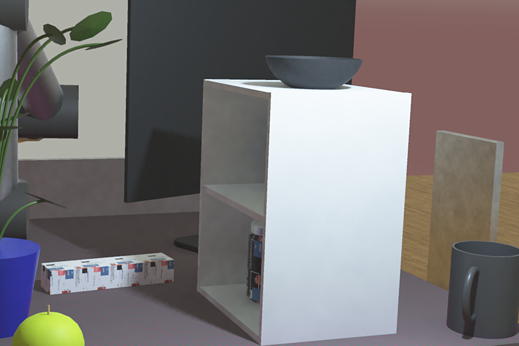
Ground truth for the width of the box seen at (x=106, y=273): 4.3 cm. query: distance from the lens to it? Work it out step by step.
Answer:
Actual size = 4.3 cm (as stated)
Endpoints: (106, 257), (108, 288)
Size in the image = √((108 - 106)² + (288 - 257)²) = 31 px
Focal length ≈ 930 px
Distance = focal length × actual size / size in the image = 930 × 4.3 / 31 = 129.0 cm
